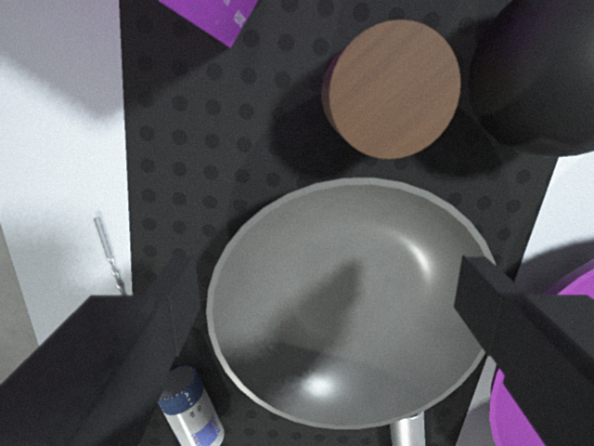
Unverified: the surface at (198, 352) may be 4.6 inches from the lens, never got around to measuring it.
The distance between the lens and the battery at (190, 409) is 8.3 inches.
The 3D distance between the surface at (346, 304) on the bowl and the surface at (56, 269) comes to 6.6 inches.
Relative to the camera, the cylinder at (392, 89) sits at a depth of 5.2 inches.
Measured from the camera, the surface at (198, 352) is 8.9 inches away.
